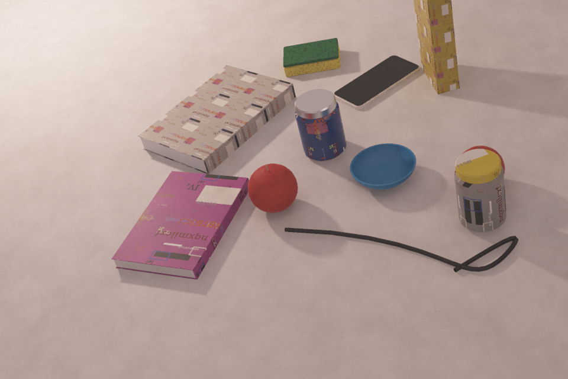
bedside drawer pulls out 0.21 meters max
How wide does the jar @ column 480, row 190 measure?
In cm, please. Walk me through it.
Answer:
Distance from the camera ≈ 124.0 cm
Edge pixels: (456, 191), (504, 188)
Span in the image = sqrt((504 - 456)^2 + (191 - 188)^2) = 48 px
Focal length ≈ 880 px
Actual span = distance from the camera * span in the image / focal length = 124.0 * 48 / 880 = 6.8 cm
